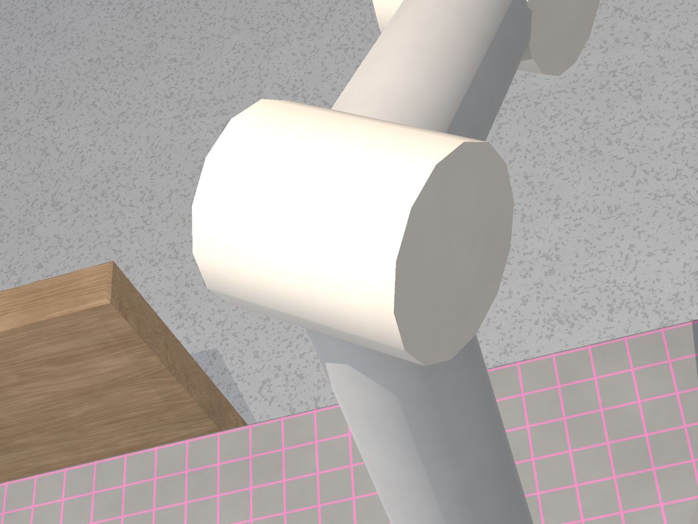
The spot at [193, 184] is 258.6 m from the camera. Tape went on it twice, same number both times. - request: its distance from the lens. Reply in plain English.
Roughly 258.6 cm. The 258.6 m figure must have the wrong number or unit.

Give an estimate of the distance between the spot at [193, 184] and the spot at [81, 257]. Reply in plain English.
They're about 25.3 cm apart.

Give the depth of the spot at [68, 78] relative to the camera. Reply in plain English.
I'd estimate 289.9 cm.

